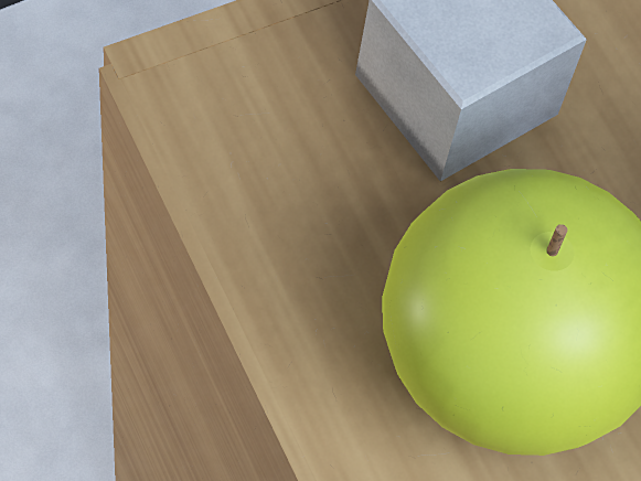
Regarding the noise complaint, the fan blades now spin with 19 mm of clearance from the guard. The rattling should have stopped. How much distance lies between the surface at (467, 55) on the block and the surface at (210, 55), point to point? about 76 mm
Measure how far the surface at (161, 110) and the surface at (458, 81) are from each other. about 82 mm
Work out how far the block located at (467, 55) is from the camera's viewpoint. about 453 mm
